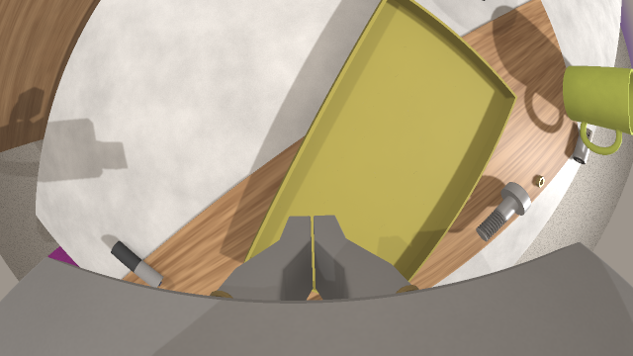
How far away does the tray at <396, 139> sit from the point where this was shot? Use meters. 0.184 m
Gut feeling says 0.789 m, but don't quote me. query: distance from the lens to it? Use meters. 0.184 m
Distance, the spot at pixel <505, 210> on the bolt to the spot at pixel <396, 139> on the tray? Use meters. 0.145 m
